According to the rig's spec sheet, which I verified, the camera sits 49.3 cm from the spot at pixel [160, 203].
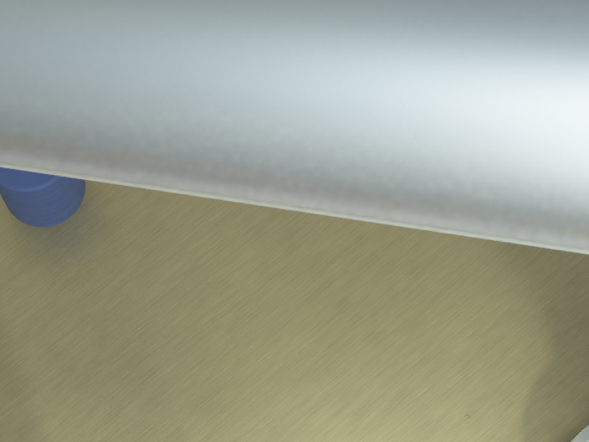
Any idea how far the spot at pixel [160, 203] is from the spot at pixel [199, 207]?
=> I get 1.3 cm.
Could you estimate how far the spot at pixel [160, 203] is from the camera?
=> From what you told me, 49.3 cm.
